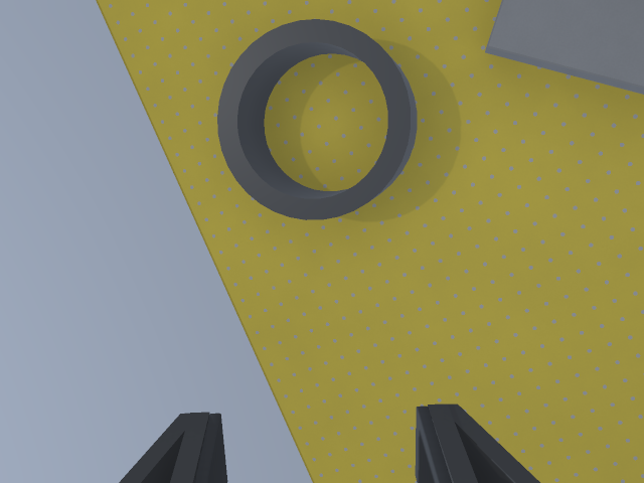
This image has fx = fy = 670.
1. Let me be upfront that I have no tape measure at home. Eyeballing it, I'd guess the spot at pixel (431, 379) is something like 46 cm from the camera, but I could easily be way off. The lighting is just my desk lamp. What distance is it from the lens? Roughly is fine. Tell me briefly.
Roughly 39 cm from the viewpoint.
